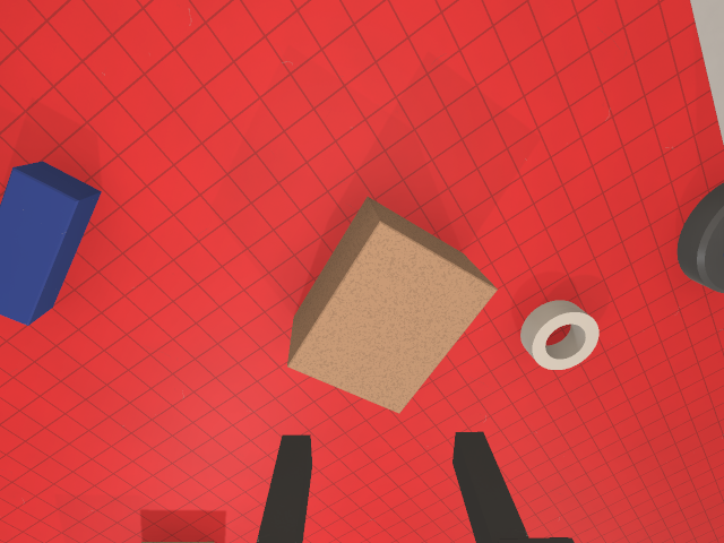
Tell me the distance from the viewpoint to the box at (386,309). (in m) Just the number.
0.221
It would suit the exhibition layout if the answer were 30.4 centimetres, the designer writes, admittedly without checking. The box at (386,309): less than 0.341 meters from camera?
Yes
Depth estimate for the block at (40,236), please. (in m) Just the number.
0.22
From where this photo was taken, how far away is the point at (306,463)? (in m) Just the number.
0.137
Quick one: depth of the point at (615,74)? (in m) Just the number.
0.24
